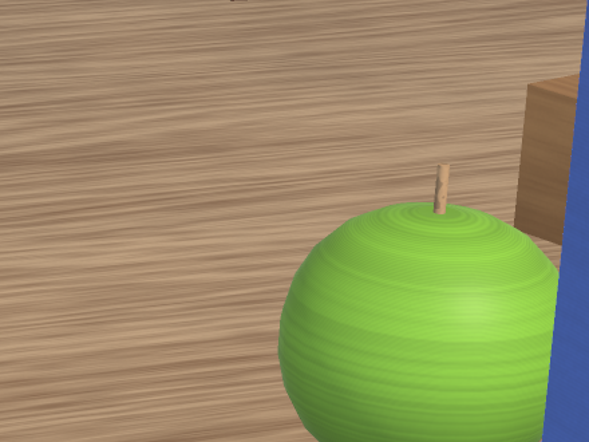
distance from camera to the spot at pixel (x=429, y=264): 80 centimetres
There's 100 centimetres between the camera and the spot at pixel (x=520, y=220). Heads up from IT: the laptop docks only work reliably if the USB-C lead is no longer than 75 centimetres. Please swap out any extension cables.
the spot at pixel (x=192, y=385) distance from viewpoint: 87 centimetres
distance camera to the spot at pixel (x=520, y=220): 100 centimetres
